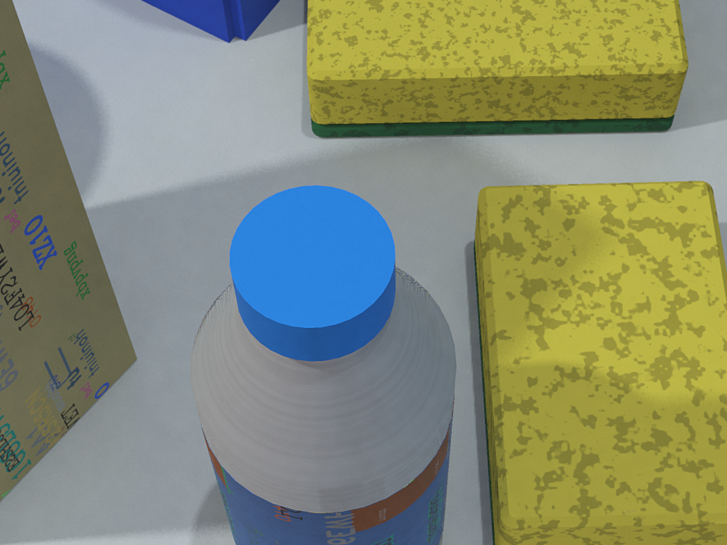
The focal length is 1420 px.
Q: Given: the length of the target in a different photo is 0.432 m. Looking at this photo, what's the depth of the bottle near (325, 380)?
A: Around 0.266 m.
